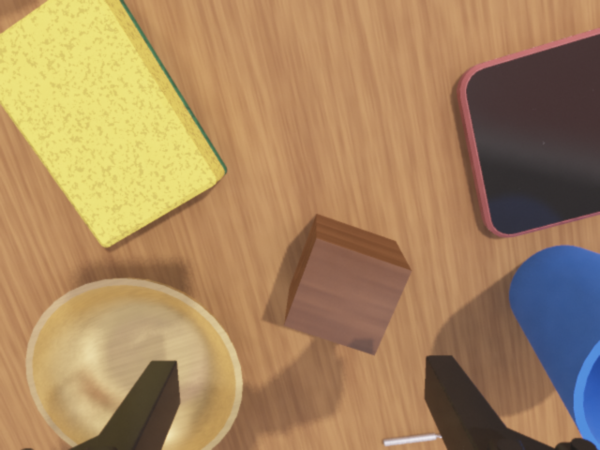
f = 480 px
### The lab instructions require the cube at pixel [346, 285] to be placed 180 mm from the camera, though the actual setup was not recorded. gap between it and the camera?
189 mm

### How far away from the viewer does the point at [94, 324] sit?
234 mm

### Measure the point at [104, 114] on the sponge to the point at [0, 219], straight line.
88 mm

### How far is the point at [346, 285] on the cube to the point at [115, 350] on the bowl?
126 mm

